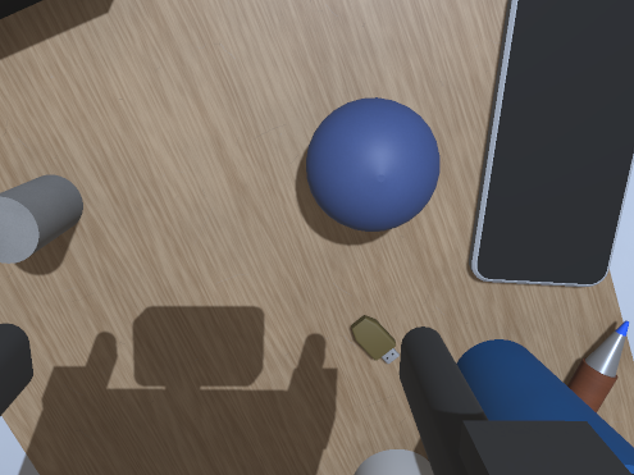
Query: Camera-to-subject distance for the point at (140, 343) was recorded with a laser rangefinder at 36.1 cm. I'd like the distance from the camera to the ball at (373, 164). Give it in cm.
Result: 26
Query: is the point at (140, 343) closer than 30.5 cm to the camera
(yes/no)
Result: No.
